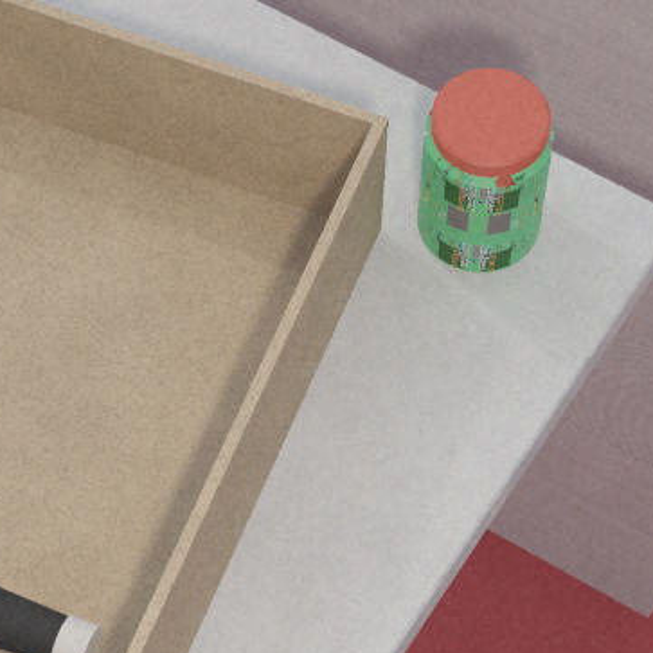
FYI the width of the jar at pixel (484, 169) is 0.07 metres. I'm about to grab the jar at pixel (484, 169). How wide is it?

0.07 metres

